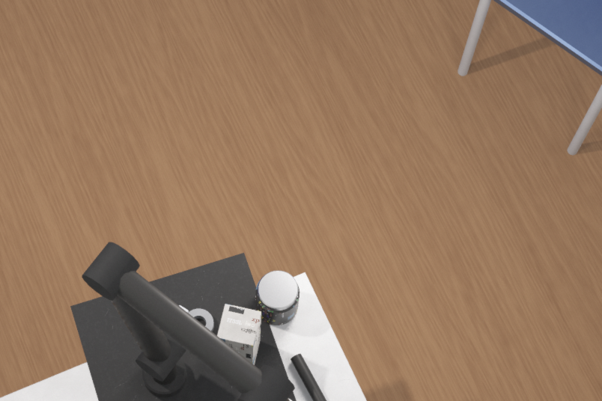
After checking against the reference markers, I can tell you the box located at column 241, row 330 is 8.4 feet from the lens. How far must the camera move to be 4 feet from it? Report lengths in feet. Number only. 4.4
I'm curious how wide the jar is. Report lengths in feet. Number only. 0.3
